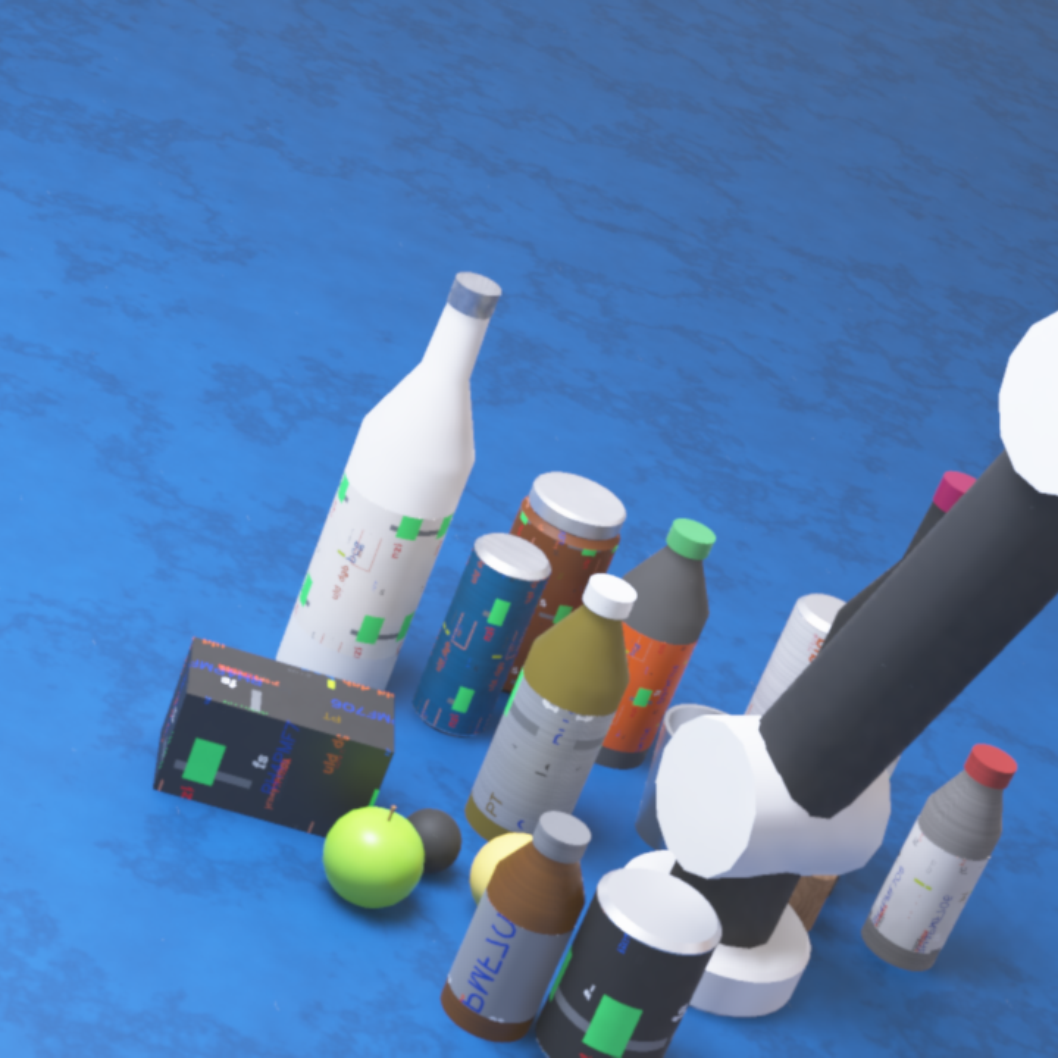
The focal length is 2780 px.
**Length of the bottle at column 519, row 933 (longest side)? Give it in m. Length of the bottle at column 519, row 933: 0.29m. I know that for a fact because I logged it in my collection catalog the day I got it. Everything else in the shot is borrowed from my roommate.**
0.29m

